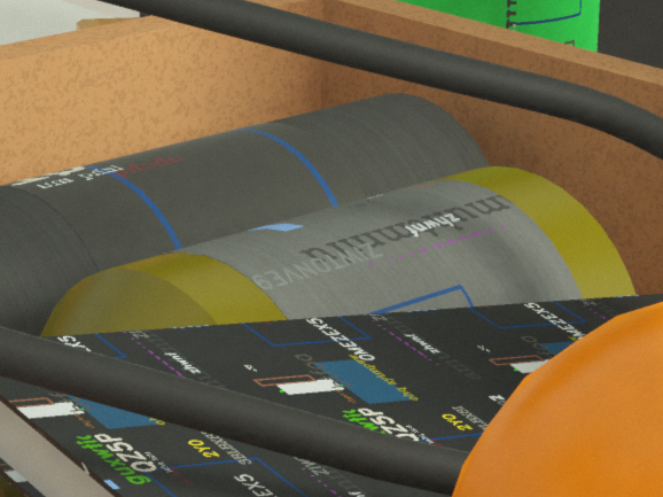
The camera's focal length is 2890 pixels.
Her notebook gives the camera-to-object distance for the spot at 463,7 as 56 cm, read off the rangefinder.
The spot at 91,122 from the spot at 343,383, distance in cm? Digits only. 14.7
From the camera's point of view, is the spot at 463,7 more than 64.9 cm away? No.
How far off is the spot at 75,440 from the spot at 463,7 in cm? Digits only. 25.2
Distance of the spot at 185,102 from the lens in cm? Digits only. 50.6
